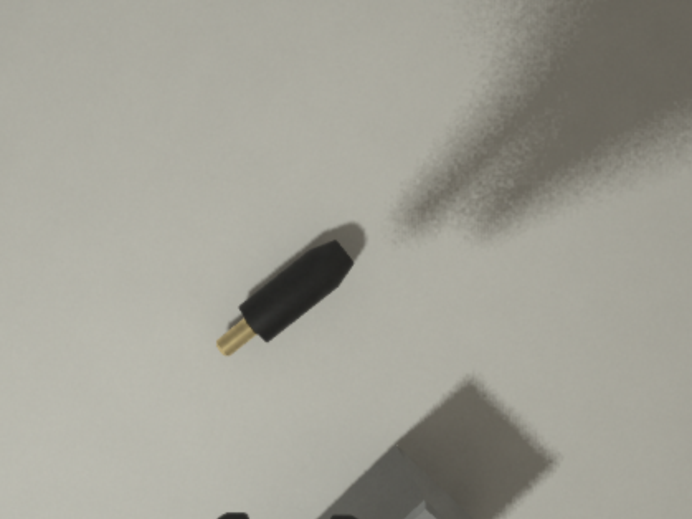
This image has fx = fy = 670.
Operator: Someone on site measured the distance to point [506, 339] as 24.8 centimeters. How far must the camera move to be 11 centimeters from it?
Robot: That comes to 13.8 centimeters.
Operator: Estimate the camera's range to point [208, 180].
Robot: The depth is 23.2 centimeters.
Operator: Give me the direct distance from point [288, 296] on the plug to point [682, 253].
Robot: Straight line: 14.3 centimeters.
